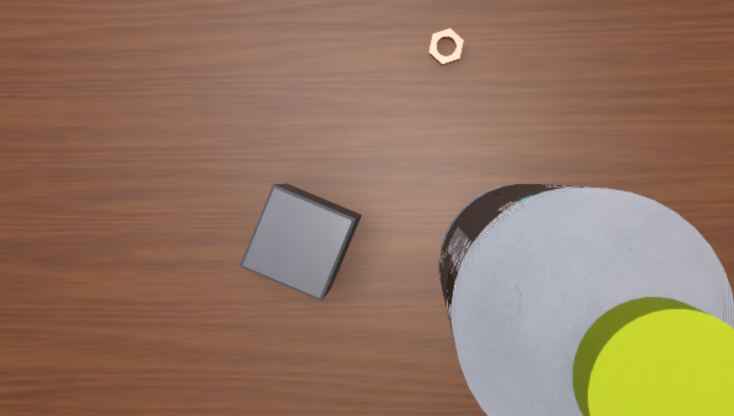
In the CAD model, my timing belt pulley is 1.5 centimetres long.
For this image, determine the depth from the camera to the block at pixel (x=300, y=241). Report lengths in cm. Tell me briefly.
The block at pixel (x=300, y=241) sits 29.1 centimetres from the camera.

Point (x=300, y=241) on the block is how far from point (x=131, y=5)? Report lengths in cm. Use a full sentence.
Taking depth into account, point (x=300, y=241) on the block and point (x=131, y=5) are 12.9 centimetres apart.

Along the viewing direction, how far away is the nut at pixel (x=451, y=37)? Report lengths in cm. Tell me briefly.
The nut at pixel (x=451, y=37) sits 31.2 centimetres from the camera.

